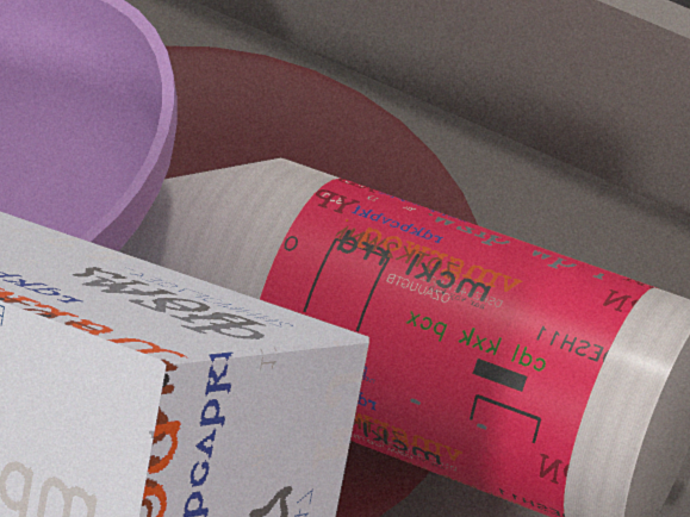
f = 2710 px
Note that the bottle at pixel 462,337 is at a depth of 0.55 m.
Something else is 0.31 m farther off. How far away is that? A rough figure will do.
0.86 m
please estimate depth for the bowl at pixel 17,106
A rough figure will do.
~0.6 m
